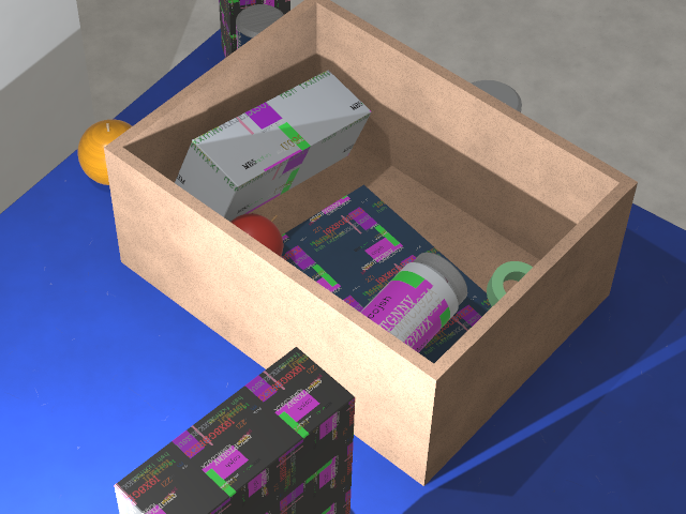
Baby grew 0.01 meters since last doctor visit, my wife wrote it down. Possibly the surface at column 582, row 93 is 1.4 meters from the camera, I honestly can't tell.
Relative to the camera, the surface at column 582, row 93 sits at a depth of 2.61 meters.
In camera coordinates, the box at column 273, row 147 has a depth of 1.47 meters.
